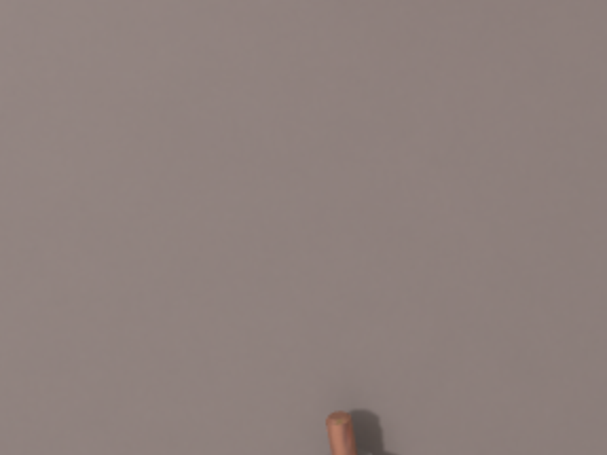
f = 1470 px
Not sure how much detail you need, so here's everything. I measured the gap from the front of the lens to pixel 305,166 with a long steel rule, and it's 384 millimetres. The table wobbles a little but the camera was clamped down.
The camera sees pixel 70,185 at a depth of 392 millimetres.
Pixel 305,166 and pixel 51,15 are 73 millimetres apart.
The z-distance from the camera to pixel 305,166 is 384 millimetres.
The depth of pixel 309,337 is 400 millimetres.
